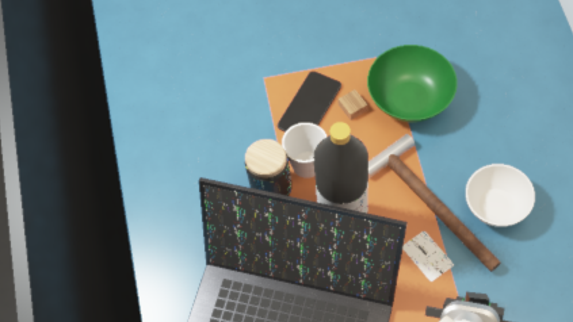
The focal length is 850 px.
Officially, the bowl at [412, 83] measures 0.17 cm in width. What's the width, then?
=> 0.17 cm can't be right. It looks like about 0.17 metres.
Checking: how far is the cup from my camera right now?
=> 1.6 metres
